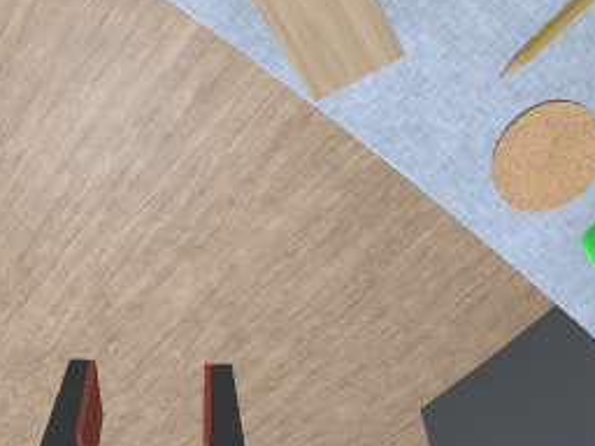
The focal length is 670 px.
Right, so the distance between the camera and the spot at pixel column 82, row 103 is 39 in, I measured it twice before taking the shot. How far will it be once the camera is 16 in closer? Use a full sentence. It works out to 23 in.
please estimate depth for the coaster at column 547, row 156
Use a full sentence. The camera sees the coaster at column 547, row 156 at a depth of 13.5 in.
